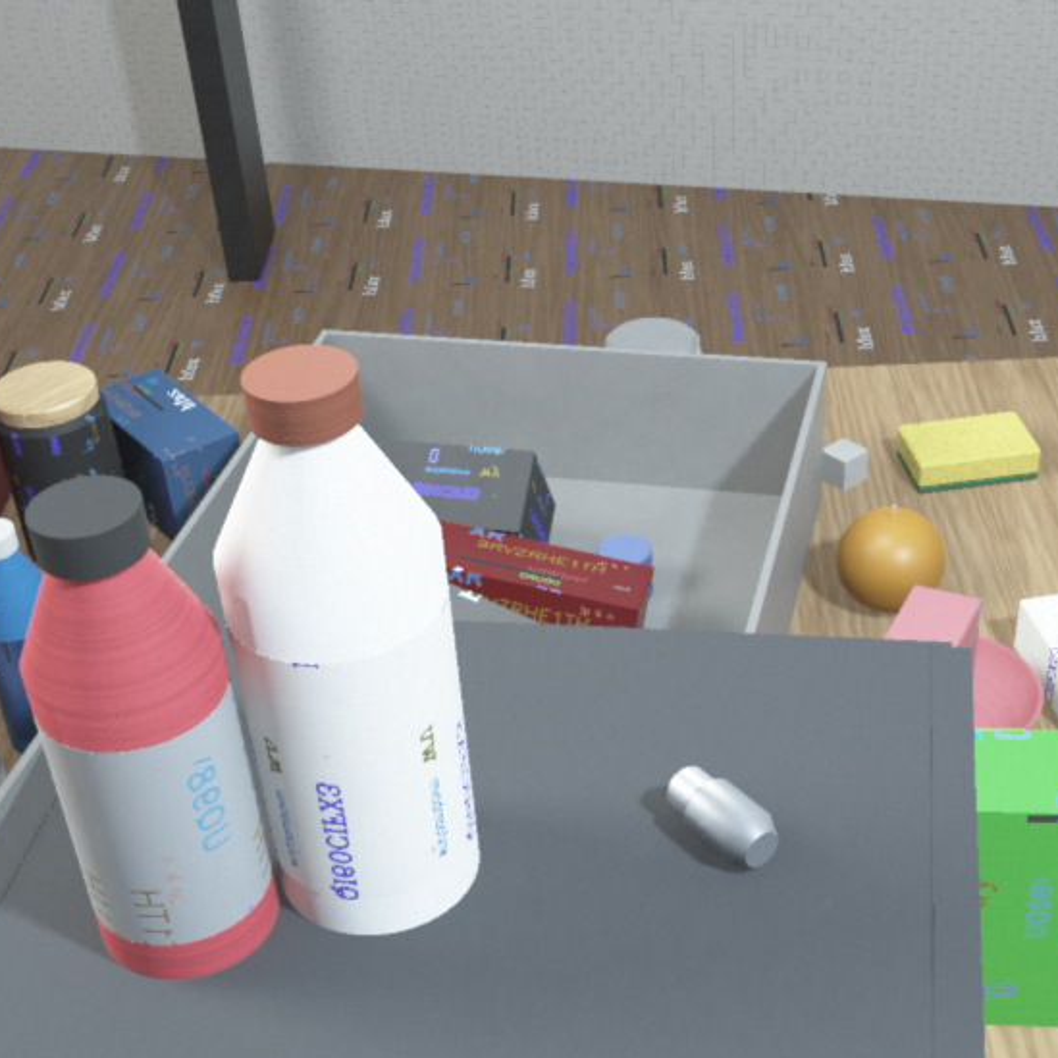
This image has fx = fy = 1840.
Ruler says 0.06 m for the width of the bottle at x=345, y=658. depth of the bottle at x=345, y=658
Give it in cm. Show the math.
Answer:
Physical span = 6.0 cm (given)
Opposite edges: (235, 660), (450, 617)
Apparent span = √((450 - 235)² + (660 - 617)²) = 219 px
Distance = focal length · physical span / apparent span = 1840 · 6.0 / 219 = 50.4 cm
